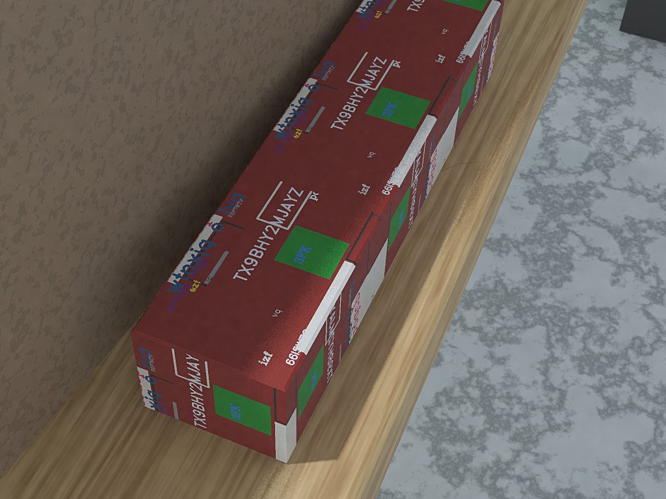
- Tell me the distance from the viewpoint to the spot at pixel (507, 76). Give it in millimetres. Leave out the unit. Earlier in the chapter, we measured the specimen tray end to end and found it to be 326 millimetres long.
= 406
